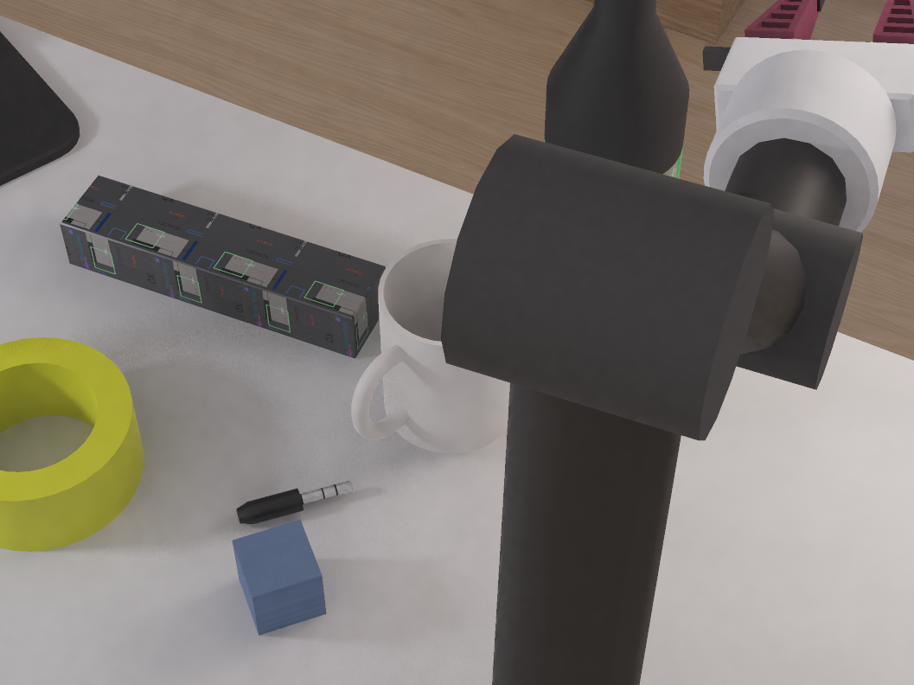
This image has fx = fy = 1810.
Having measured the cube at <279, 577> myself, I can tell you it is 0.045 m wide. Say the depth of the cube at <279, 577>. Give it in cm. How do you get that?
Actual span = 4.5 cm (as stated)
Edge pixels: (242, 588), (318, 564)
Span in the image = sqrt((318 - 242)^2 + (588 - 564)^2) = 80 px
Depth = focal length * actual span / span in the image = 1810 * 4.5 / 80 = 101.8 cm
